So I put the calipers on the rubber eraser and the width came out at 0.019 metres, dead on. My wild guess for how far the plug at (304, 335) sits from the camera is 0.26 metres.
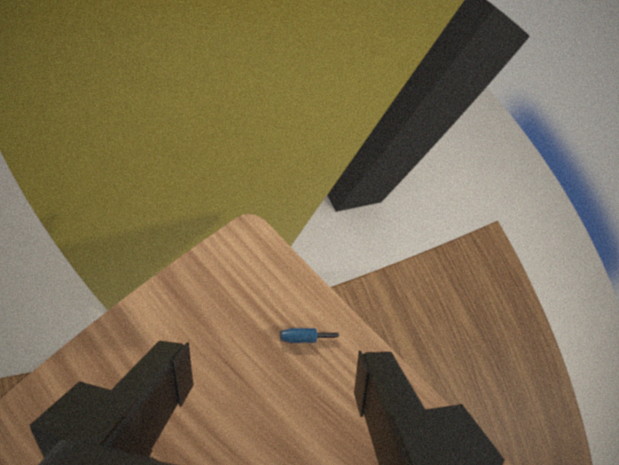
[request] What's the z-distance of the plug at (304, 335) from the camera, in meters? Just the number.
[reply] 0.198
